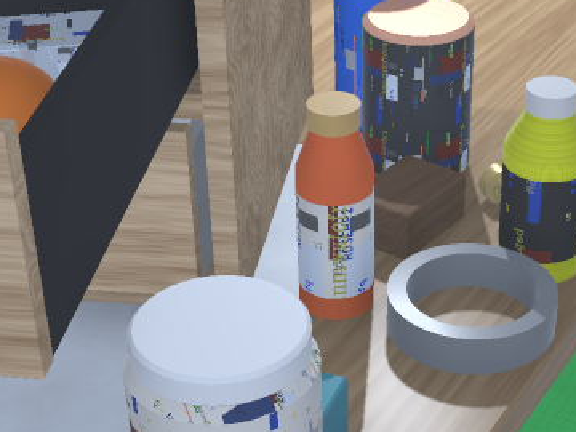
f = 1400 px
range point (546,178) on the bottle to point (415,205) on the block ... 92 millimetres
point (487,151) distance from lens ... 986 millimetres
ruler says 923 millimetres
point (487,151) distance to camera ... 923 millimetres
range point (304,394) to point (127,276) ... 240 millimetres
